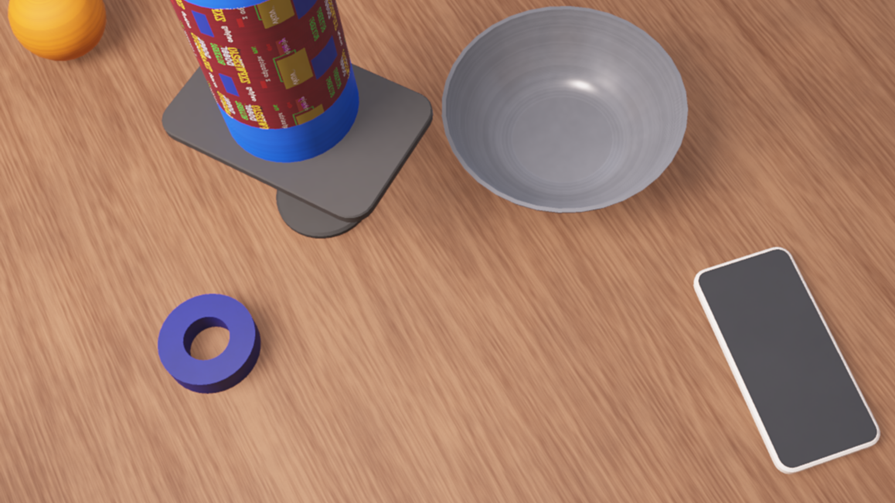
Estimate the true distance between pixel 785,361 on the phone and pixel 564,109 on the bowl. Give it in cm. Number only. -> 25.3
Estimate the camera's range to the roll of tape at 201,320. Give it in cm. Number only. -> 76.2
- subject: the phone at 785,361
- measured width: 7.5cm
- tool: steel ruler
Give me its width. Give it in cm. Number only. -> 7.5
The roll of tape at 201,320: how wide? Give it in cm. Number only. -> 6.6
